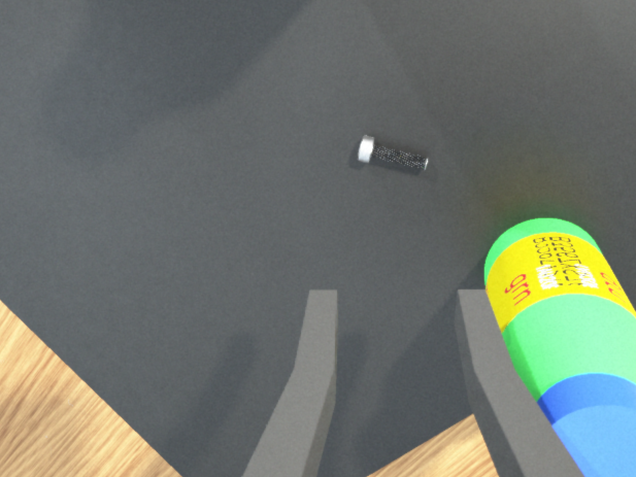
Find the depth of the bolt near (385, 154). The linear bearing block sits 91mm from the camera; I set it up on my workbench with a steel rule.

about 233mm

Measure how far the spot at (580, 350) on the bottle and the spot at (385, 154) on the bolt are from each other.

about 101mm

